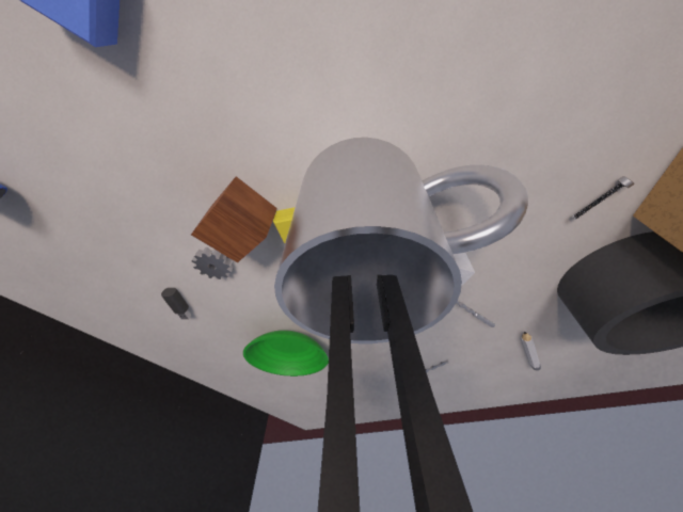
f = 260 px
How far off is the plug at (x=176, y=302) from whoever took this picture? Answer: ~24.1 cm
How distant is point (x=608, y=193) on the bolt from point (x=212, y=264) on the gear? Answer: ~27.8 cm
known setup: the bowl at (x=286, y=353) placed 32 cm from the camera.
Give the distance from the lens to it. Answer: 32 cm
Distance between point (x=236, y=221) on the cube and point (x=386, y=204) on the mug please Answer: ~9.3 cm
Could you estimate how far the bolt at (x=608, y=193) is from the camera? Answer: ~16.1 cm
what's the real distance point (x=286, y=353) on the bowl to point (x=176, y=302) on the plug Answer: ~14 cm
